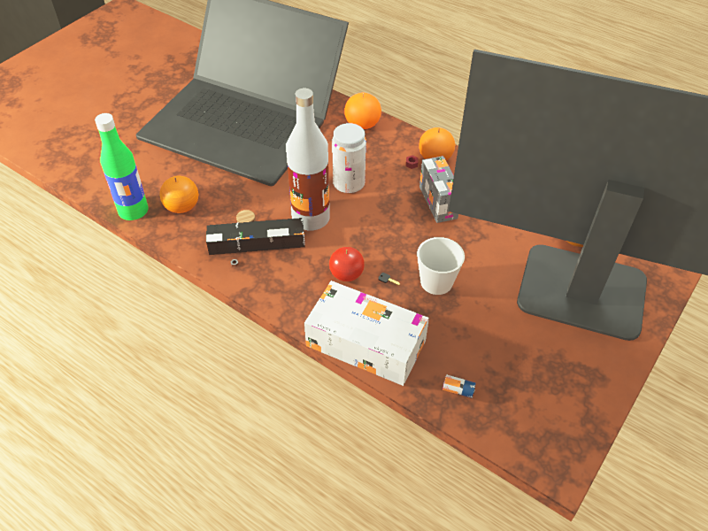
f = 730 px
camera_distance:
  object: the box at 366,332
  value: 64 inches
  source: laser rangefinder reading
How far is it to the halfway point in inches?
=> 32 inches
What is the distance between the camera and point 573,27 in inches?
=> 160 inches
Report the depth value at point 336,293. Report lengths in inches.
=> 66.8 inches
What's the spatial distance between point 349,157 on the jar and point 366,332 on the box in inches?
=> 21.1 inches
